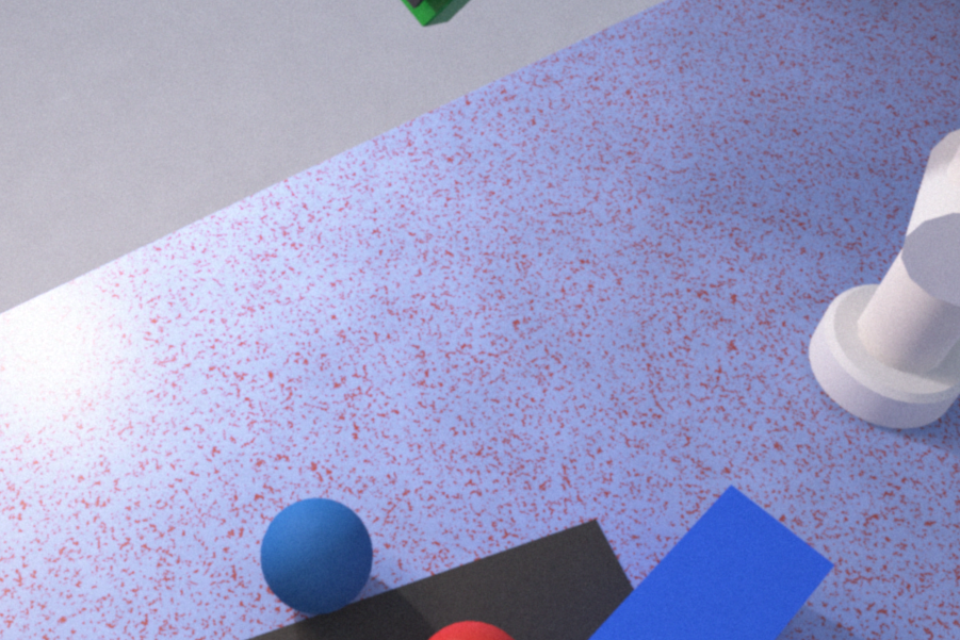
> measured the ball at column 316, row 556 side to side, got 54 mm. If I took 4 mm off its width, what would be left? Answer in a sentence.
That comes to 50 mm.
